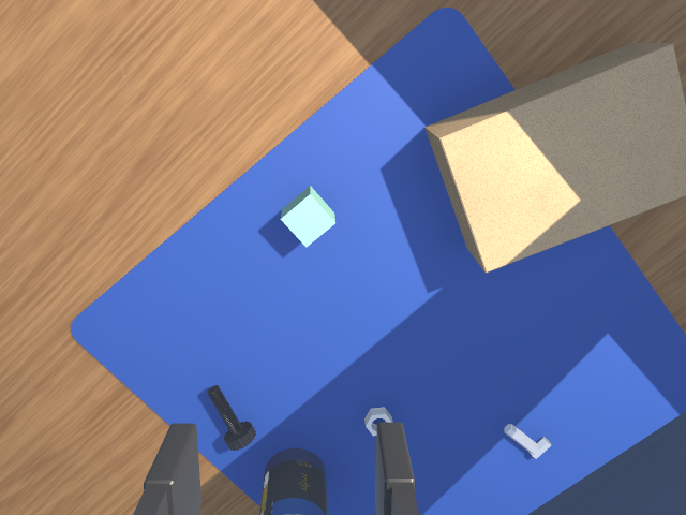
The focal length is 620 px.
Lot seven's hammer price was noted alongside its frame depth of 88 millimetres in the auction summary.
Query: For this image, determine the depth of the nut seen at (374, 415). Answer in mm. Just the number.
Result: 488
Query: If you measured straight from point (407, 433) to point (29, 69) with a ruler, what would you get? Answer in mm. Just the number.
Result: 384
